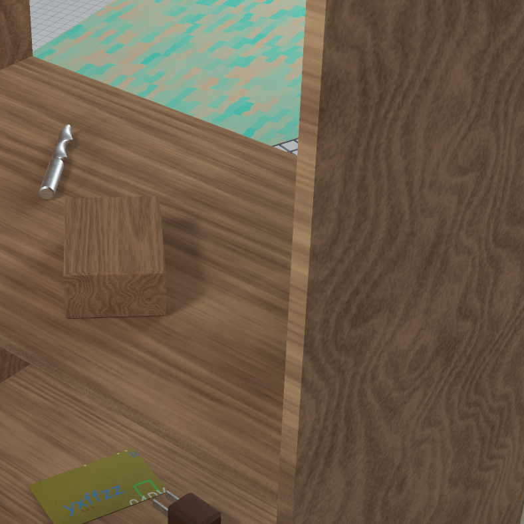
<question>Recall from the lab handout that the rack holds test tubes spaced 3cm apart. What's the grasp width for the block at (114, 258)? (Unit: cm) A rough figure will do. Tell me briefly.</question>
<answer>It measures about 5cm.</answer>
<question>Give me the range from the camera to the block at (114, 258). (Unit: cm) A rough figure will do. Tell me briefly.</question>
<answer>That's 68cm.</answer>
